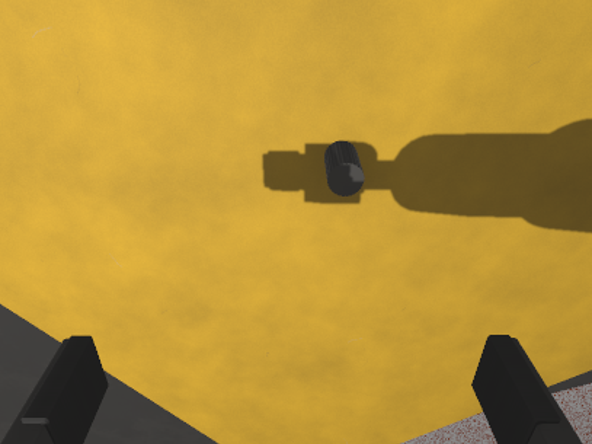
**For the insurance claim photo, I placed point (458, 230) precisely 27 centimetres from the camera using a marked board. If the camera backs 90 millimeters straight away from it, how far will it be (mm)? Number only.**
360

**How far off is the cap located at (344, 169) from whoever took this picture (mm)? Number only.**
215

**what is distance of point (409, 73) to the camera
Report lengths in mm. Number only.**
221

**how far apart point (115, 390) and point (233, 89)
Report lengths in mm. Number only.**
280

